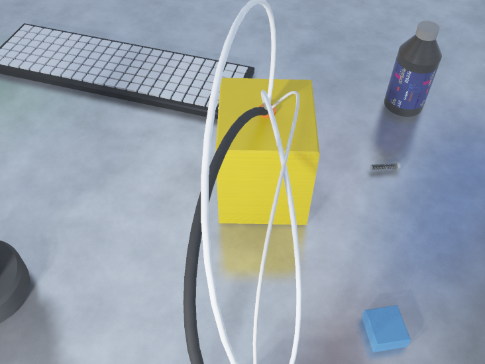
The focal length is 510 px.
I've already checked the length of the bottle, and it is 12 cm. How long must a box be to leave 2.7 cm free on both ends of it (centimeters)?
17.4
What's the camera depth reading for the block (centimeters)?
45.7
